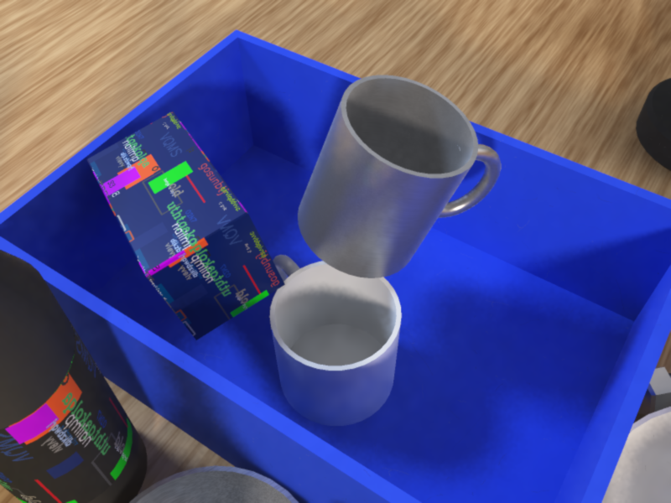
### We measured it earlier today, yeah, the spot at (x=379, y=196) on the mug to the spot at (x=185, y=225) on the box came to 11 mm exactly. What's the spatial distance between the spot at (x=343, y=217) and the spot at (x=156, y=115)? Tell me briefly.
Estimated: 19 centimetres.

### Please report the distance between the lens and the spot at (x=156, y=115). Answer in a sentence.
It's 49 centimetres away.

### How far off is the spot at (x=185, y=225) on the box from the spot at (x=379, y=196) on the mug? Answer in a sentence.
About 11 centimetres, going by the photo. Is 11 mm a typo?

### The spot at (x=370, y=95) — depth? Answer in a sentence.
The spot at (x=370, y=95) sits about 41 centimetres away.

